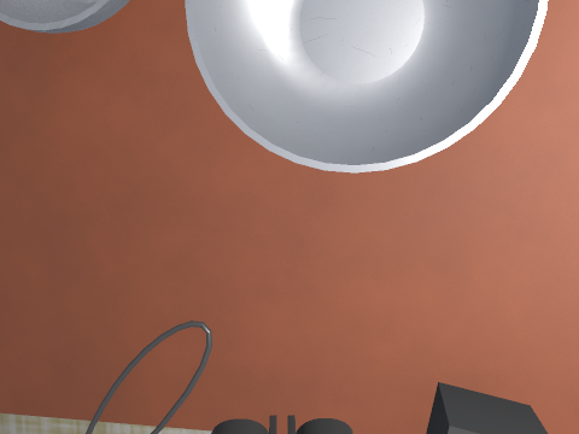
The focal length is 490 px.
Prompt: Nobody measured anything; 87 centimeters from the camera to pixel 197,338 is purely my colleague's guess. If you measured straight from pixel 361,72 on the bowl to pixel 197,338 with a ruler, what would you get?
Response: Approx. 15.6 centimeters

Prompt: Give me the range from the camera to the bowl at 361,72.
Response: Approx. 22.6 centimeters

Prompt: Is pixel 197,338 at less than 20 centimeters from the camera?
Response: No

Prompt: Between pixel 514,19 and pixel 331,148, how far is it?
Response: Approx. 8.6 centimeters

